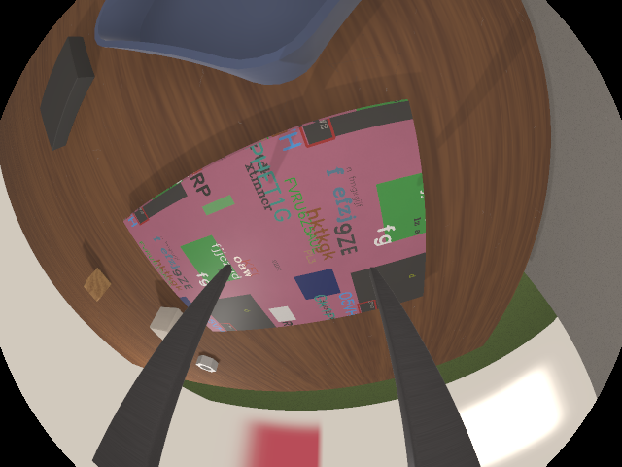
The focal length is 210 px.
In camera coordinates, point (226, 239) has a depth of 0.128 meters.
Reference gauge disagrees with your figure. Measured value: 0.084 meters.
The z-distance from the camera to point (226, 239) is 0.084 meters.
